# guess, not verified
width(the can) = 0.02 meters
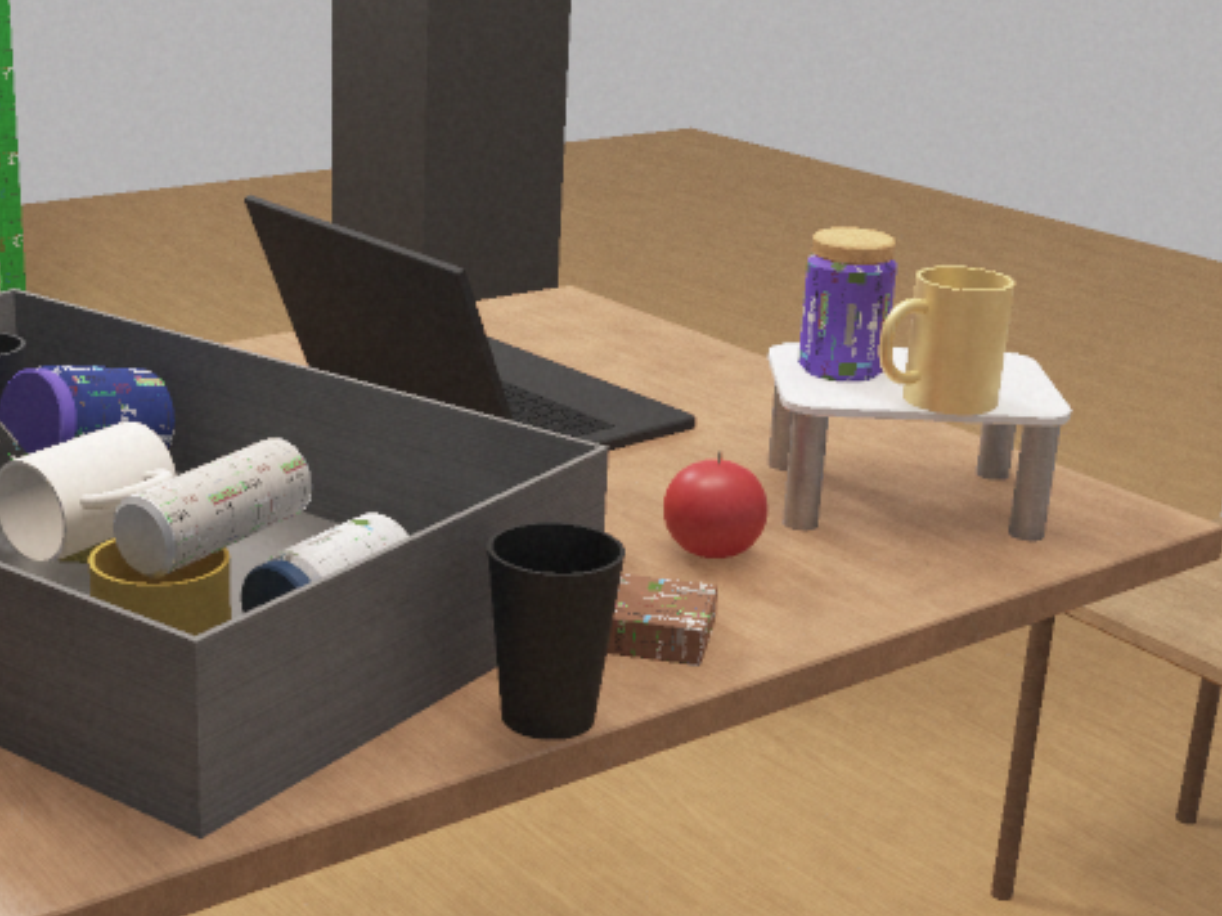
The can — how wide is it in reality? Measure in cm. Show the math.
Depth ≈ 121.6 cm
Edge pixels: (195, 468), (229, 543)
Size in the image = √((229 − 195)² + (543 − 468)²) = 82 px
Focal length ≈ 1950 px
Physical size = depth × size in the image ÷ focal length = 121.6 × 82 ÷ 1950 = 5.1 cm
